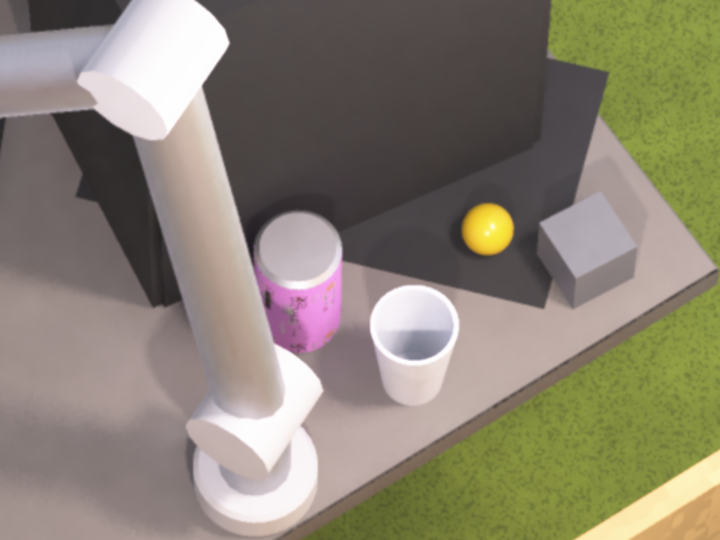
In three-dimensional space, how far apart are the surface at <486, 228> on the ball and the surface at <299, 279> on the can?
Somewhere around 0.19 meters.

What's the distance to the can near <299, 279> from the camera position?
I'd say 4.6 meters.

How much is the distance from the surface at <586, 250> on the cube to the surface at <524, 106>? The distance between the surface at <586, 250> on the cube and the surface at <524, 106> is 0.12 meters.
That's given as 0.12 meters.

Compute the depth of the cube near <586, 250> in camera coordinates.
4.58 meters from the camera.

